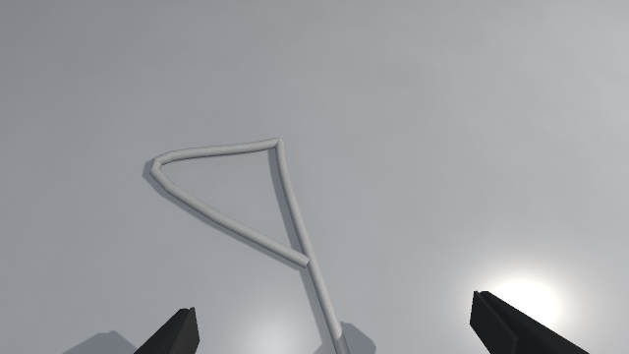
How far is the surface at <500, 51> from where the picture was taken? About 9.7 inches.
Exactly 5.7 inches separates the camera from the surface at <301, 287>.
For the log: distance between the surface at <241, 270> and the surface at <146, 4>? 8.1 inches
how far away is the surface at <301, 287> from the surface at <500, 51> 9.3 inches
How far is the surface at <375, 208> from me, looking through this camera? That's 6.6 inches.
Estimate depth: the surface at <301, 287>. Based on your figure, 5.7 inches.
